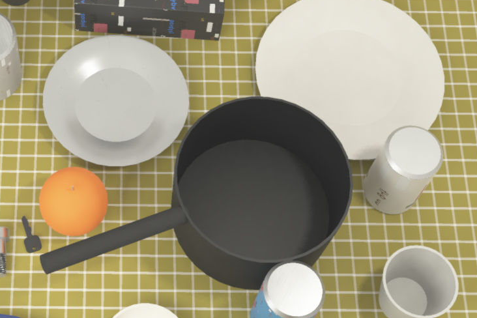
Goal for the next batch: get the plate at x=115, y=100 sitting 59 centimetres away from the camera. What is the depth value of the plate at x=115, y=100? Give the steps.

Physical size ≈ 18.2 cm
Endpoints: (43, 100), (188, 100)
Size in pixels = 188 − 43 = 145 px
Focal length ≈ 1100 px
Distance = focal length × physical size / size in pixels = 1100 × 18.2 / 145 = 138.1 cm
